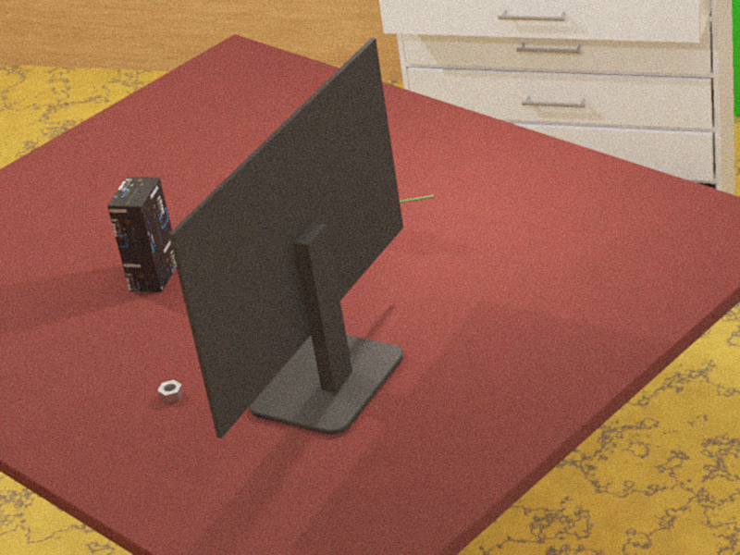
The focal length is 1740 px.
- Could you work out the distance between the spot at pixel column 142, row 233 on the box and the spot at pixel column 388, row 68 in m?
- It comes to 2.55 metres.
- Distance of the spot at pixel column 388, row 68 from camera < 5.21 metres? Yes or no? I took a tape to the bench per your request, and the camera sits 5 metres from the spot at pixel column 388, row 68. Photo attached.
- yes
